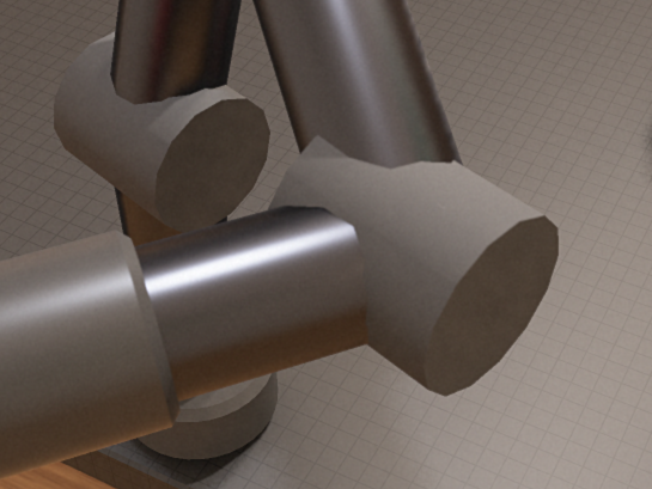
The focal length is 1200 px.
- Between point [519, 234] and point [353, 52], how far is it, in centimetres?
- around 6.5 centimeters
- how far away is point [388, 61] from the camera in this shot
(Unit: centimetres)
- around 31.3 centimeters
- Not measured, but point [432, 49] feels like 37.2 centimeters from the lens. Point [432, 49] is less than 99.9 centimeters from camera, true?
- yes
